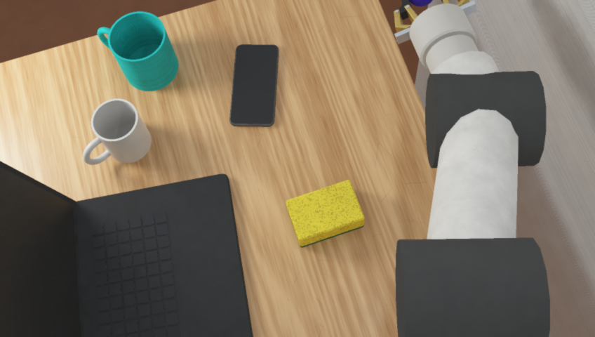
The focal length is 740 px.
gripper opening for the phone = 7 cm.
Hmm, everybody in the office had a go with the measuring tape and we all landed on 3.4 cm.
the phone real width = 3.4 cm.
